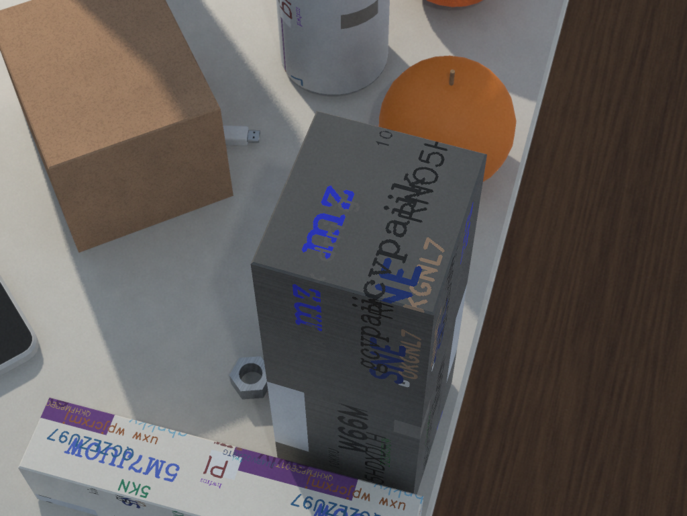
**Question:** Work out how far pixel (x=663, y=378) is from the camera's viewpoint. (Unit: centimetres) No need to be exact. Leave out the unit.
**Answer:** 156

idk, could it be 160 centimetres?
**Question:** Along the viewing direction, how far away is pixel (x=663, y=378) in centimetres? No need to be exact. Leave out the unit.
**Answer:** 156

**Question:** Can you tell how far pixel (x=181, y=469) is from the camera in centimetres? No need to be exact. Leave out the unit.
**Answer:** 57

